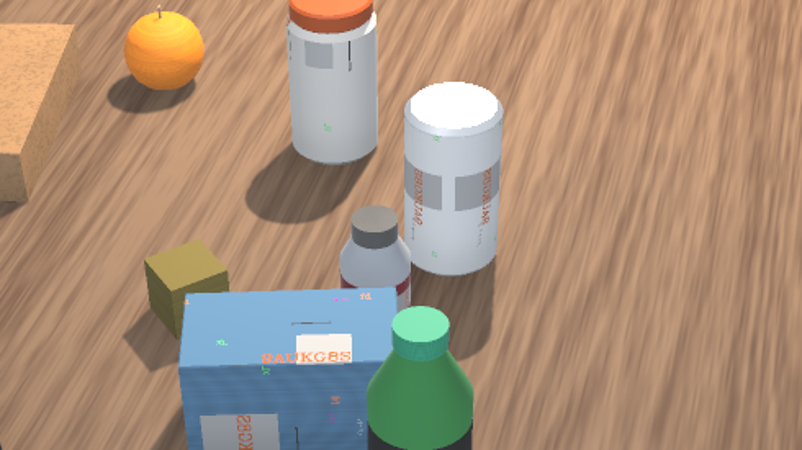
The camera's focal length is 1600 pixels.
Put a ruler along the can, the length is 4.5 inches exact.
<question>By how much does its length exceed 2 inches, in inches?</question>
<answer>2.5 inches</answer>
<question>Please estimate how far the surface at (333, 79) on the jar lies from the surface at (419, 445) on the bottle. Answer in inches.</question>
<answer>About 14.1 inches</answer>
